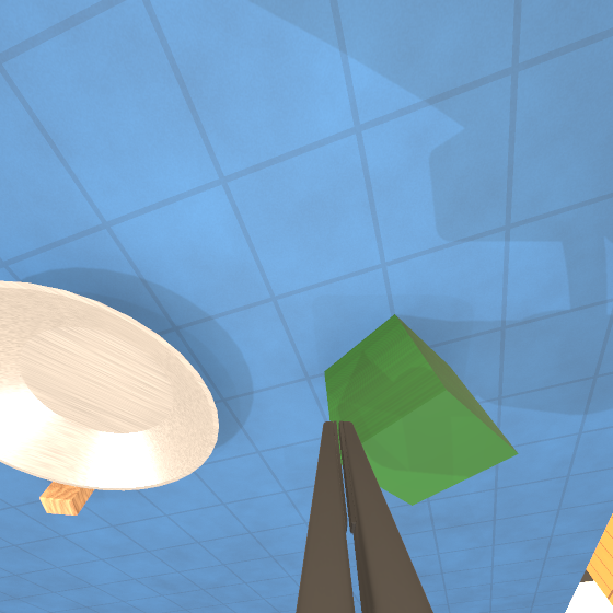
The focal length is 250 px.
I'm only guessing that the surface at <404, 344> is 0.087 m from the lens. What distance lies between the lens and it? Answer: 0.12 m
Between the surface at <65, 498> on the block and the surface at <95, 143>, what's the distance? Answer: 0.241 m
